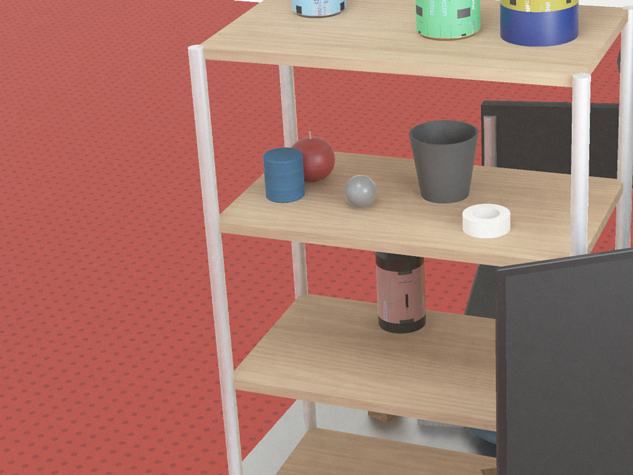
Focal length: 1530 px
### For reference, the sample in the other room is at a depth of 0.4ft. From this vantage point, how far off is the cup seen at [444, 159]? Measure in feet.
Roughly 6ft from the viewpoint.

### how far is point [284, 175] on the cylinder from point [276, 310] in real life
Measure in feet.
My estimate is 8.3ft.

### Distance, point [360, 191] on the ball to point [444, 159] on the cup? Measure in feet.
About 0.4ft.

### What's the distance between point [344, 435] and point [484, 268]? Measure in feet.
It's about 4.5ft.

